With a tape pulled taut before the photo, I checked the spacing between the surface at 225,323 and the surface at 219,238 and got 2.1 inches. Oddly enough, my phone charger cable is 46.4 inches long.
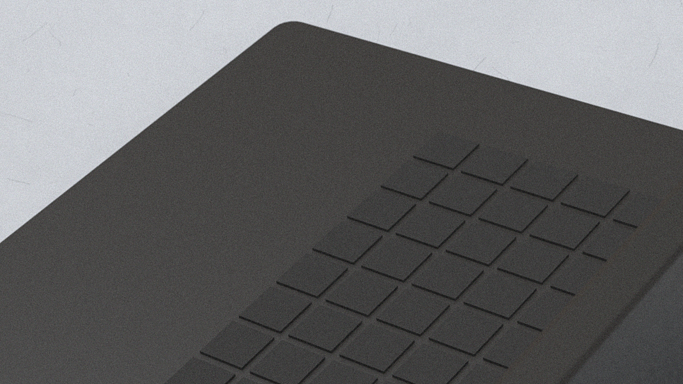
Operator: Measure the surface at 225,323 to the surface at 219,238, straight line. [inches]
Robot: Measured in 3D, the distance from the surface at 225,323 to the surface at 219,238 is 2.1 inches.
